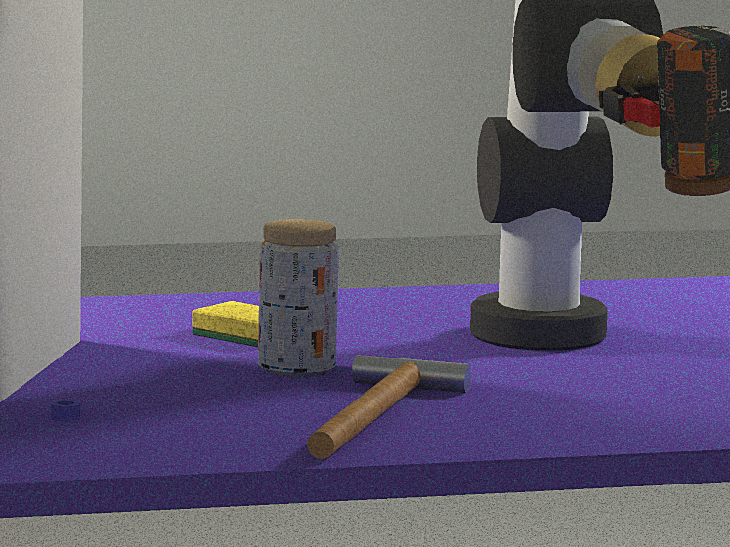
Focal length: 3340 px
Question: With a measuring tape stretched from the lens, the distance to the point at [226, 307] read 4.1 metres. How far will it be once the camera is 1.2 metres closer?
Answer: 2.9 metres

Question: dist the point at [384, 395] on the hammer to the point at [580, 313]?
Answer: Around 0.5 metres

